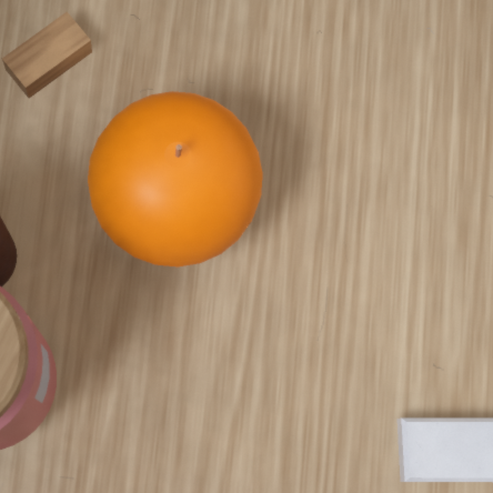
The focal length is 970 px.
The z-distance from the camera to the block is 50.2 cm.
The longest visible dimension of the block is 4.3 cm.
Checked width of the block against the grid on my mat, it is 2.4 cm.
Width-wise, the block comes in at 2.4 cm.
